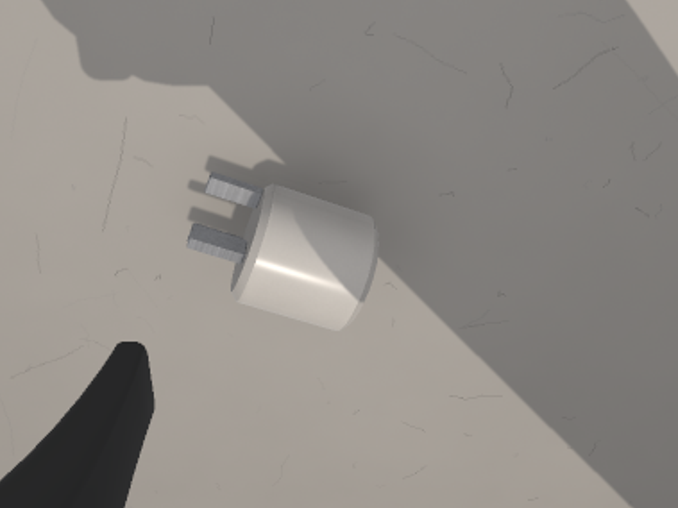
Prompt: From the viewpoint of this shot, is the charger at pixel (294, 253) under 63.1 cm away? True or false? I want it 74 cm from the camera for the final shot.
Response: True

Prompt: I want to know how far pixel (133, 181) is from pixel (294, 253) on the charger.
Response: Around 6.9 cm

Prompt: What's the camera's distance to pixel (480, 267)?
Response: Around 27.1 cm

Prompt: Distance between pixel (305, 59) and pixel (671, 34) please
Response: Around 11.8 cm

